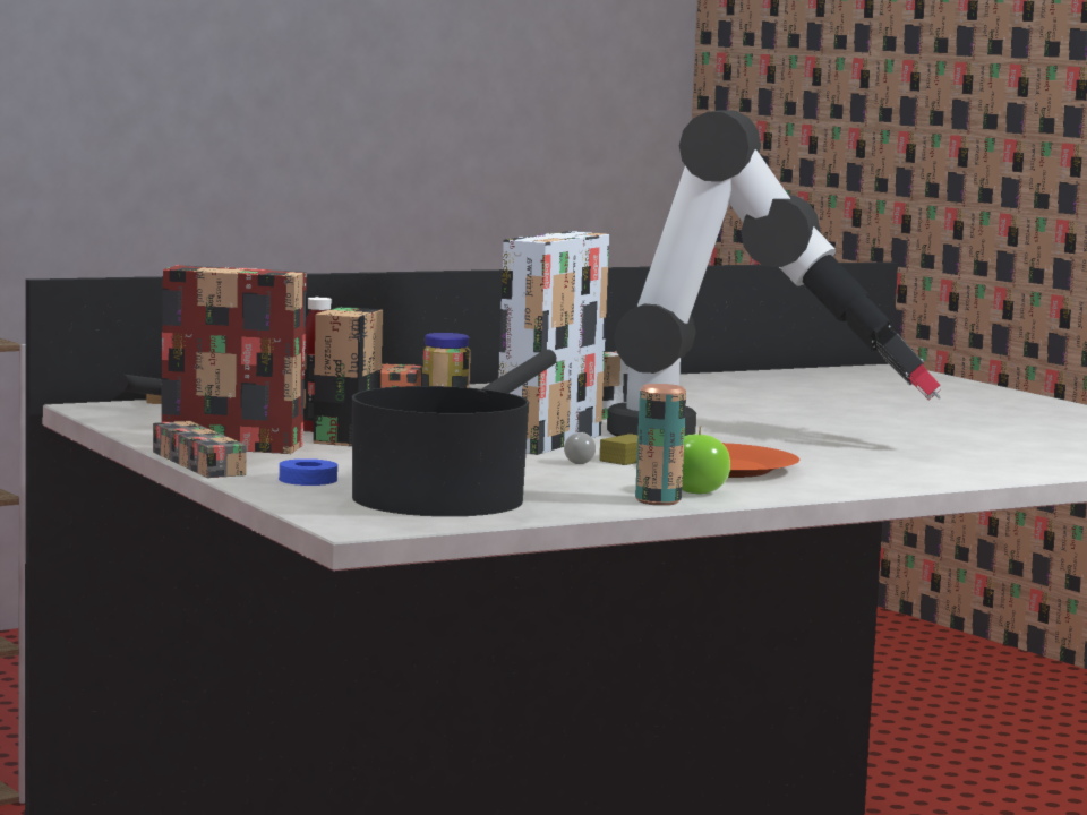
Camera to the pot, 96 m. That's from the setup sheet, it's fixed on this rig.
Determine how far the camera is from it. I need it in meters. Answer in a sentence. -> I think there's been a mix-up: it looks like 2.53 m, not 96 m.
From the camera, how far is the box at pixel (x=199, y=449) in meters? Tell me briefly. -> 2.73 m, roughly.
